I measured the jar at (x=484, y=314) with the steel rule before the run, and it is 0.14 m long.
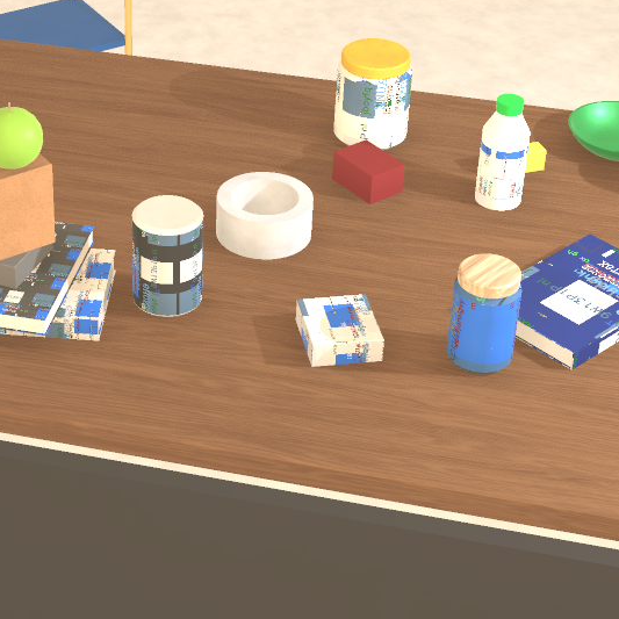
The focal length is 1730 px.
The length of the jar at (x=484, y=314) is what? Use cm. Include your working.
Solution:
Physical size = 14.0 cm (given)
Answer: 14.0 cm
